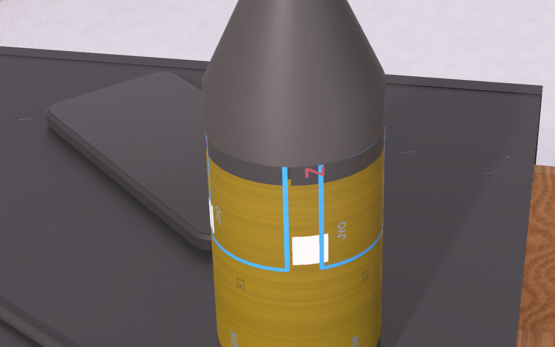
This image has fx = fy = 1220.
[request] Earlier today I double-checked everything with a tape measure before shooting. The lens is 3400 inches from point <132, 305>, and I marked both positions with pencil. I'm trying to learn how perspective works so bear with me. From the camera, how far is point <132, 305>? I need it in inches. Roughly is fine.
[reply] About 18 inches, going by the photo. Is 3400 inches a typo?
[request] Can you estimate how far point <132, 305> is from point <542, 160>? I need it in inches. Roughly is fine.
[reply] 110 inches
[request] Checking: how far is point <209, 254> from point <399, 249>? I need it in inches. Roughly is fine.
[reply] 3 inches
